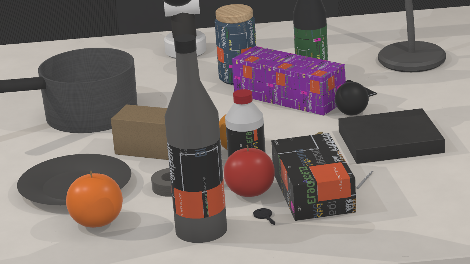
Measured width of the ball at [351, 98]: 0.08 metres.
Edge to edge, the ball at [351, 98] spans 0.08 metres.
